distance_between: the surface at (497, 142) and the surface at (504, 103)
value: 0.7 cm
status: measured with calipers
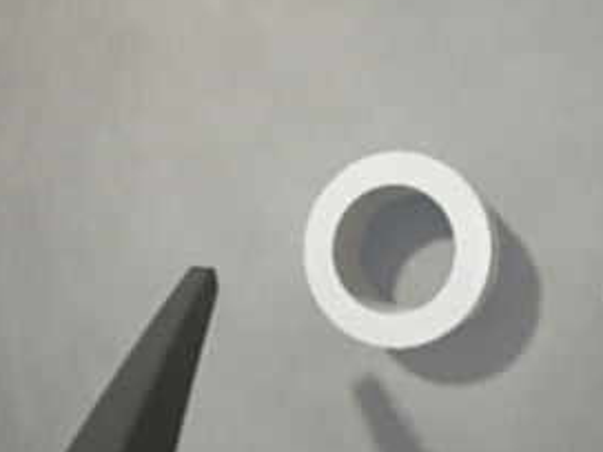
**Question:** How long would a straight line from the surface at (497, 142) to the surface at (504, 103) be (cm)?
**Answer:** 0.7 cm.

